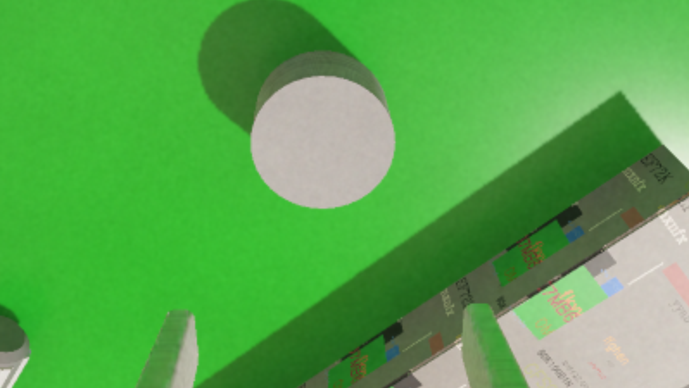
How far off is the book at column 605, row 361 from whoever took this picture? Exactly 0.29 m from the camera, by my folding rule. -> 0.29 m.
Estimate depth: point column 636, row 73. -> Approximately 0.274 m.
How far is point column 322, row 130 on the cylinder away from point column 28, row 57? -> Approximately 0.104 m.
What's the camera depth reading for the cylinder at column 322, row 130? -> Approximately 0.25 m.
